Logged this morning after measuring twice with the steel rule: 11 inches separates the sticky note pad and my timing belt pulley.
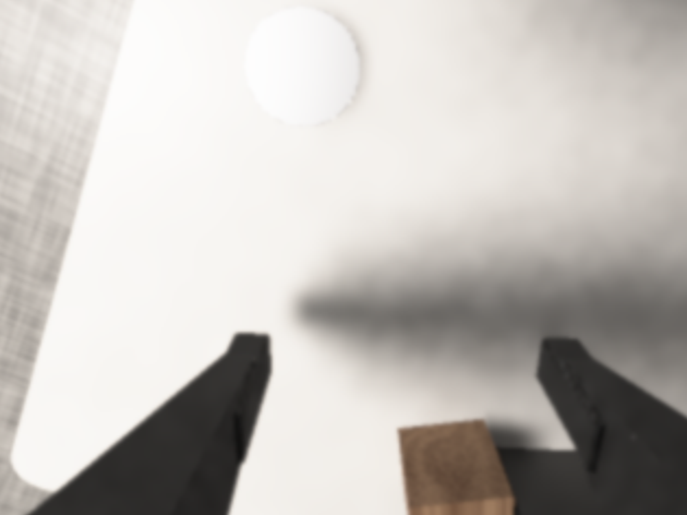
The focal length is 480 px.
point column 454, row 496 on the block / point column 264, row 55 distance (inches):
5
